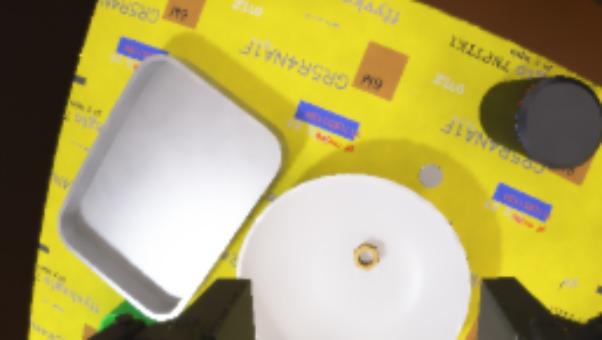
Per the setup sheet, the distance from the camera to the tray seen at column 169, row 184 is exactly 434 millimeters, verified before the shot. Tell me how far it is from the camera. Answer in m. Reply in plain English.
The camera is 0.434 m from the tray seen at column 169, row 184.
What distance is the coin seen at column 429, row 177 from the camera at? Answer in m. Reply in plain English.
That's 0.396 m.
